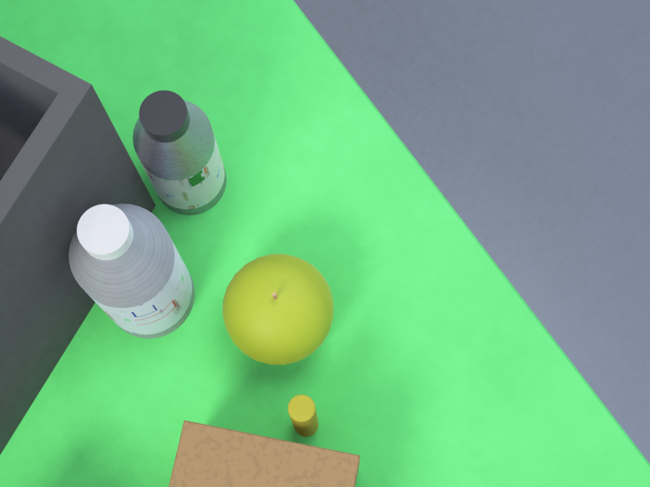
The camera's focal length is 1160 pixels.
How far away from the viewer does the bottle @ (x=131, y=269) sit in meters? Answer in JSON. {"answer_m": 0.69}
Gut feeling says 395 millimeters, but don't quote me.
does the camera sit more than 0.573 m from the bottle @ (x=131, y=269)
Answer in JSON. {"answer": true}
